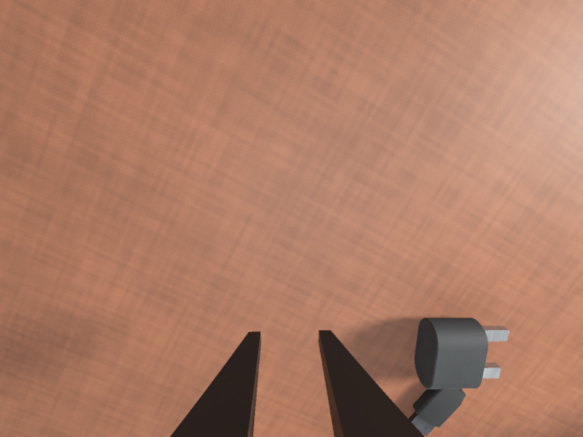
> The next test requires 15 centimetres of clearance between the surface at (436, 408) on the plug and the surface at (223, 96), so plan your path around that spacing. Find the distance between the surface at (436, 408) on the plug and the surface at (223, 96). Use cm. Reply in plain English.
That's roughly 19.4 centimetres.
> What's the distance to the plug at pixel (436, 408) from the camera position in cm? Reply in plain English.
16.3 centimetres, roughly.
